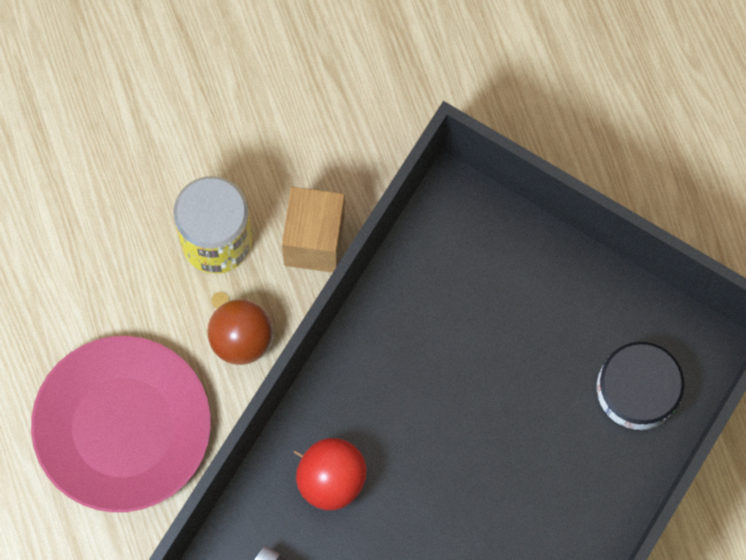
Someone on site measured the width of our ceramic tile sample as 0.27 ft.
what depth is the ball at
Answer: Roughly 7 ft.
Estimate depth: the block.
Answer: Roughly 7 ft.
